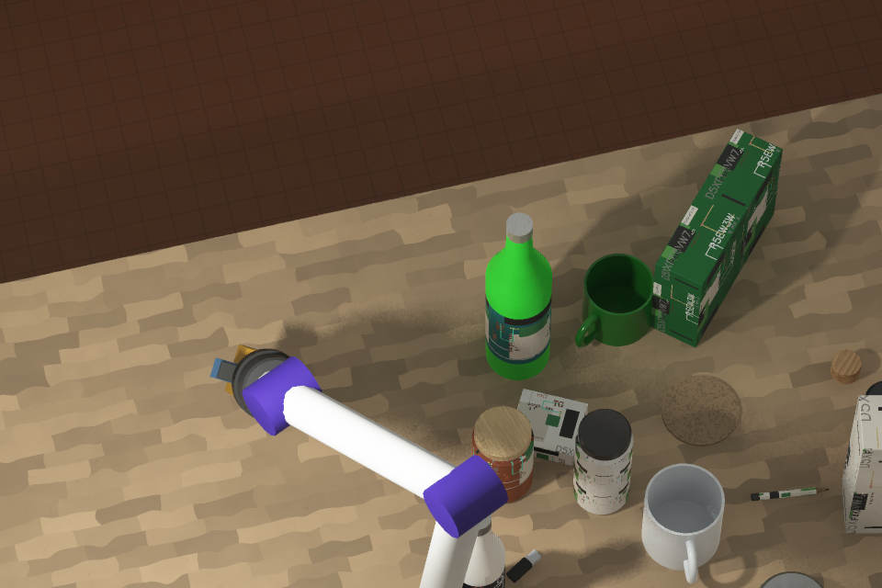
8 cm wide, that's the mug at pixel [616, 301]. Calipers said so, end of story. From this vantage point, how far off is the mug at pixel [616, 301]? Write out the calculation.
Physical span: about 8.0 cm (given)
Edges: (583, 299), (652, 305)
Apparent span = sqrt((652 - 583)^2 + (305 - 299)^2) = 69 px
Focal length: about 3520 px
Distance from the camera = focal length * physical span / apparent span = 3520 * 8.0 / 69 = 408.1 cm
